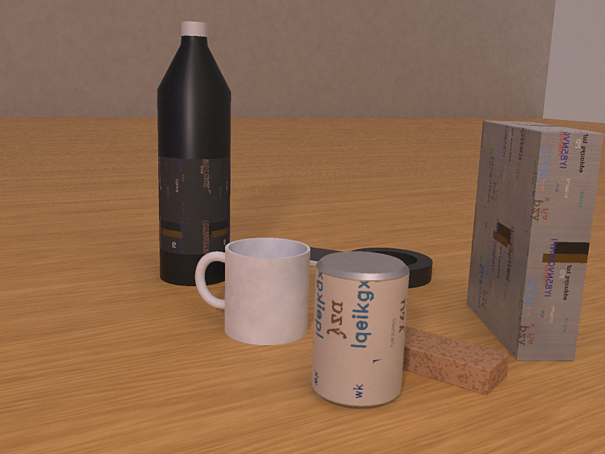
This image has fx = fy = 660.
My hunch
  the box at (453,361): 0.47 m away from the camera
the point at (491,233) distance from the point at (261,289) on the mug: 0.25 m
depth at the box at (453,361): 0.56 m
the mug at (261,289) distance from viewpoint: 0.62 m
